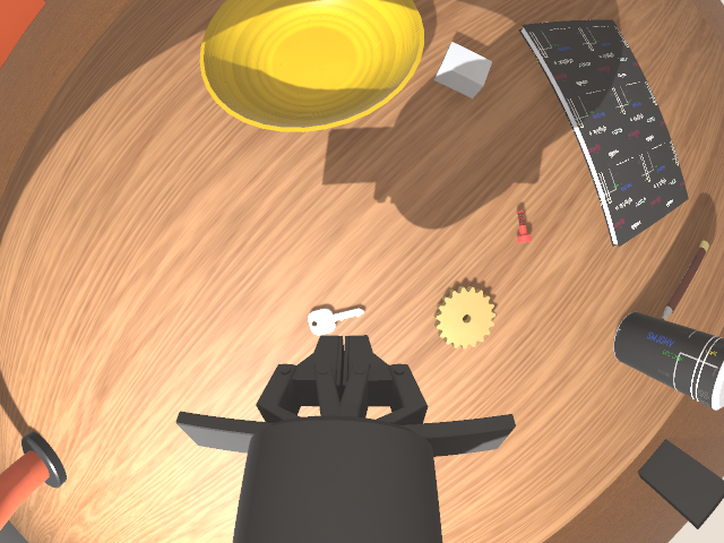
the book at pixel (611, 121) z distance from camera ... 215mm
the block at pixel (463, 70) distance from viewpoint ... 195mm
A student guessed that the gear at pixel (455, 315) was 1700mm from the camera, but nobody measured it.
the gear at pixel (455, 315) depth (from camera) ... 230mm
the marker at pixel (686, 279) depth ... 232mm
